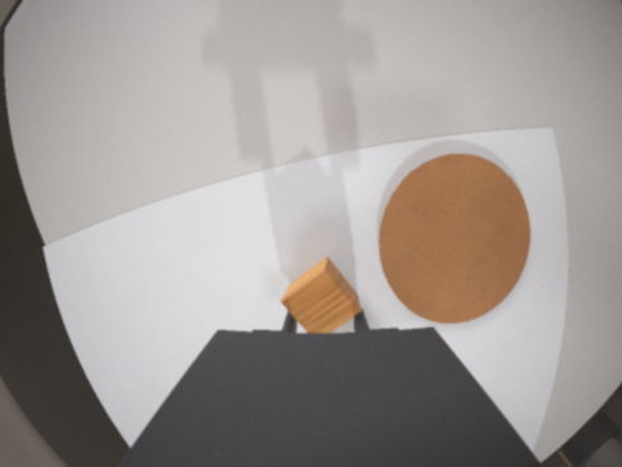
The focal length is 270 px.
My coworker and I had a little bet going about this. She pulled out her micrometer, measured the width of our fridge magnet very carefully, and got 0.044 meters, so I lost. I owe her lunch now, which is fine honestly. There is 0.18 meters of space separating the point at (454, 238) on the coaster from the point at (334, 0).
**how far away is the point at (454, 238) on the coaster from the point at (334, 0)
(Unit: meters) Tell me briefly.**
From what you told me, 0.18 meters.

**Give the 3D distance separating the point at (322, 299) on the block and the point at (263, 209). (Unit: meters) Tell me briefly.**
It comes to 0.06 meters.

